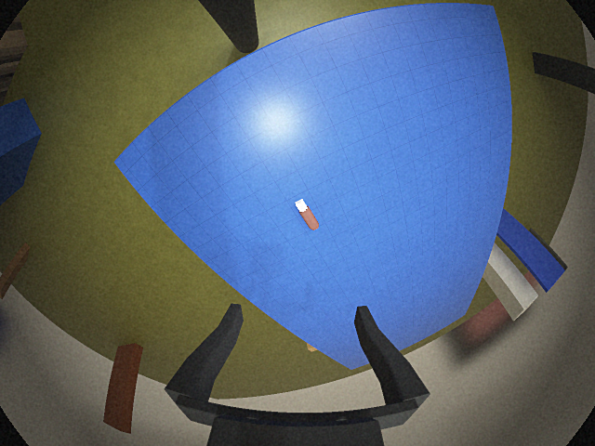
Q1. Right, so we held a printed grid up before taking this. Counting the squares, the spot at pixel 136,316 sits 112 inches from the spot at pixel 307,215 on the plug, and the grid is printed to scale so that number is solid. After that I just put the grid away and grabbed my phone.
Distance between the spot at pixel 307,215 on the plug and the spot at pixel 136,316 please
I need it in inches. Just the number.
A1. 112

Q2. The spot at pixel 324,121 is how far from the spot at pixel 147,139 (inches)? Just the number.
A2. 12

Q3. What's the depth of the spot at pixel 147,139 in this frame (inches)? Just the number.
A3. 12

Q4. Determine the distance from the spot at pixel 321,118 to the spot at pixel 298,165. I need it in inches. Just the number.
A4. 4

